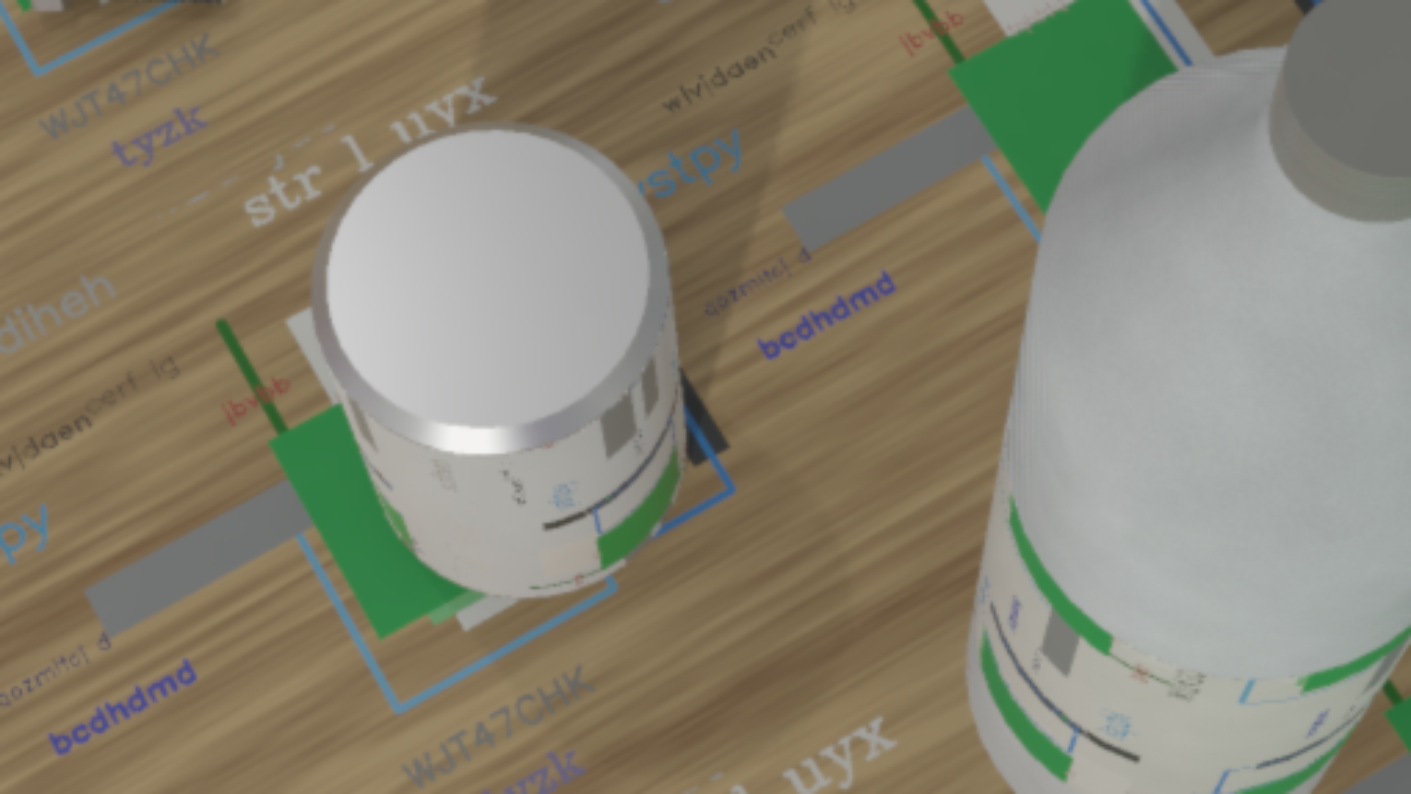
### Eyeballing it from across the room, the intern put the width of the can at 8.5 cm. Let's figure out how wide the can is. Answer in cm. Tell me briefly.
The width across the can works out to 7.1 cm.

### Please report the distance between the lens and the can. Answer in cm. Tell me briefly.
The camera sees the can at a depth of 64.7 cm.

